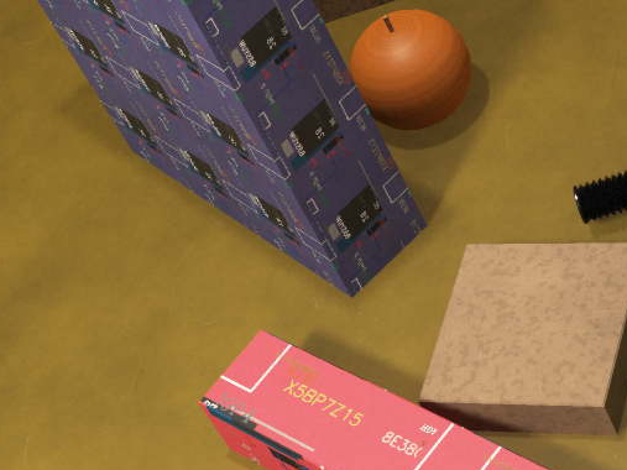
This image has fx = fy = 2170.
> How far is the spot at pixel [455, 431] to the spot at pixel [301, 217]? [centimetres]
15
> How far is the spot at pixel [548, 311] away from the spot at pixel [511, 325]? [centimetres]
2
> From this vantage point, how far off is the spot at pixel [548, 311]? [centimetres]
99
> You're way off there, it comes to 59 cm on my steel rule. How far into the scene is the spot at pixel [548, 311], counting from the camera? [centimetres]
59
